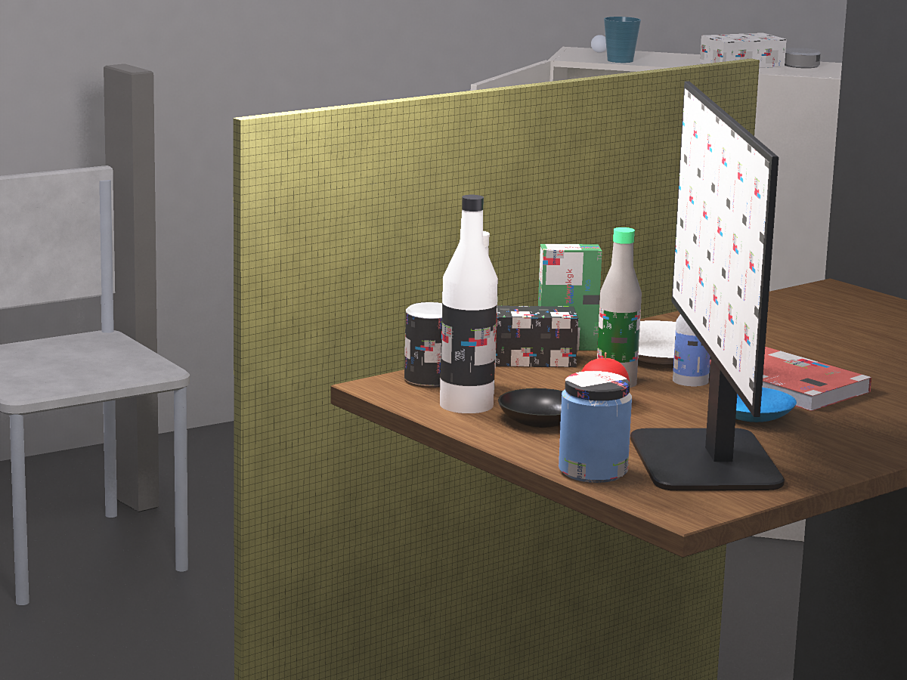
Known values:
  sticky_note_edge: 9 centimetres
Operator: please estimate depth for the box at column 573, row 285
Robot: approx. 325 centimetres
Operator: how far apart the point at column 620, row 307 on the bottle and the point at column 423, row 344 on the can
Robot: approx. 29 centimetres
